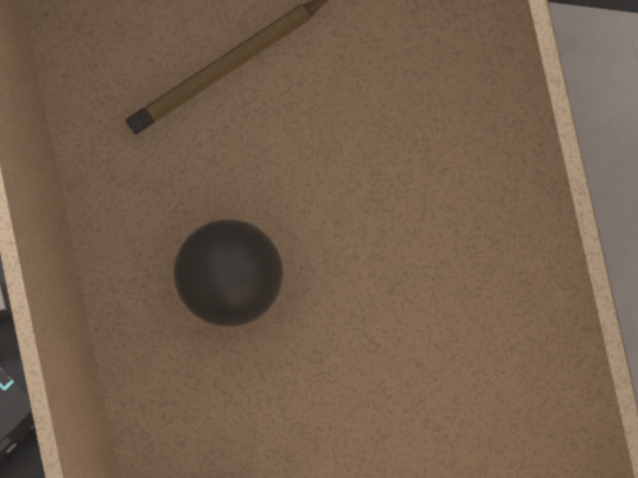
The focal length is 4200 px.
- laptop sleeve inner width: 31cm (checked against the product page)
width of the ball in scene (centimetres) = 6
